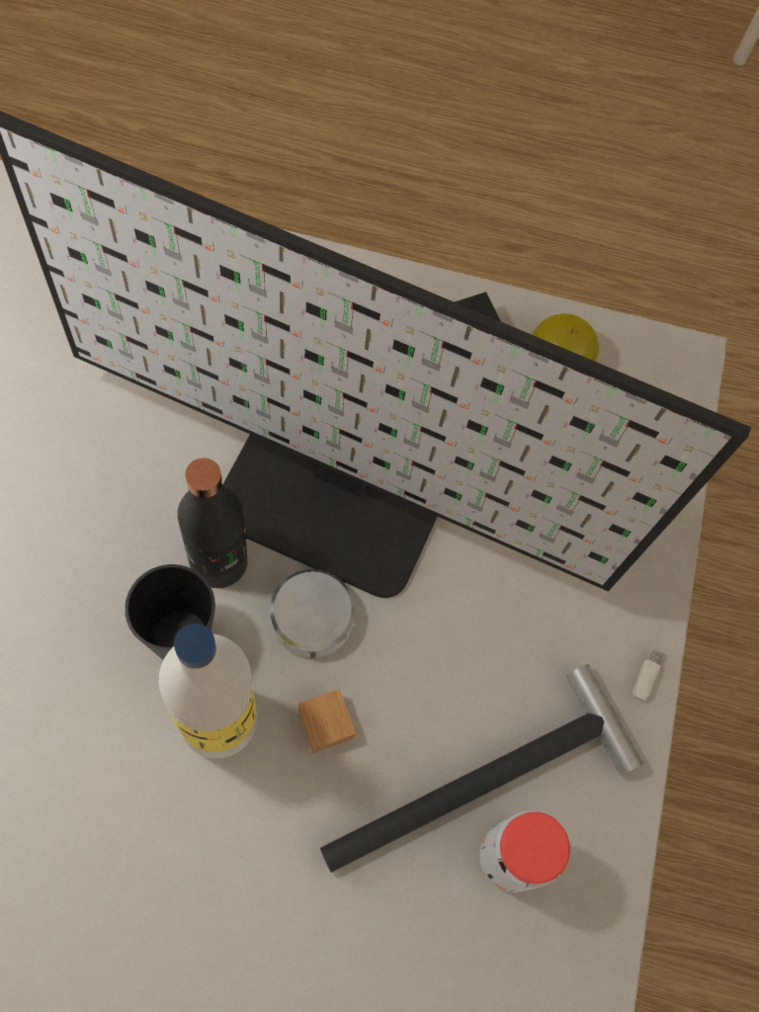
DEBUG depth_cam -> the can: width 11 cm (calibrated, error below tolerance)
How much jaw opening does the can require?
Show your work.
True size = 11.0 cm (from the question)
There's nothing to calculate: the width is 11.0 cm.
